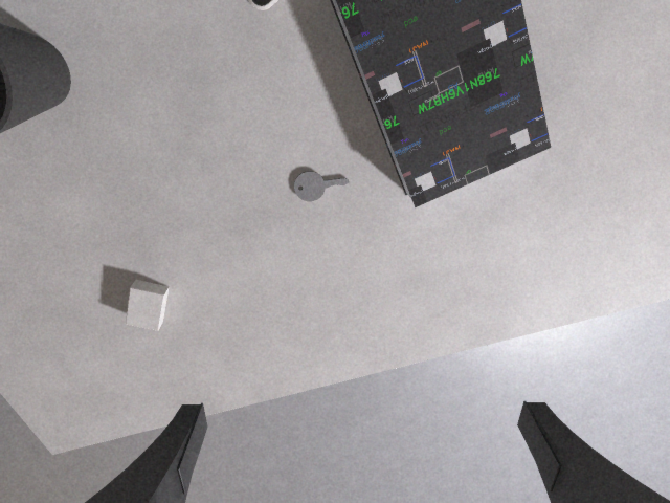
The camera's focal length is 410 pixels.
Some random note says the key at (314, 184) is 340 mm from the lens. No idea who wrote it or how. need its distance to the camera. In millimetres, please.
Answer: ~356 mm
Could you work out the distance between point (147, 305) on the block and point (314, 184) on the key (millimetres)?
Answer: ~194 mm
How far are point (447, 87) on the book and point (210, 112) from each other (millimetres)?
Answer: ~186 mm
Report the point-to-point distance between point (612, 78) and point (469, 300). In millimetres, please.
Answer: ~233 mm
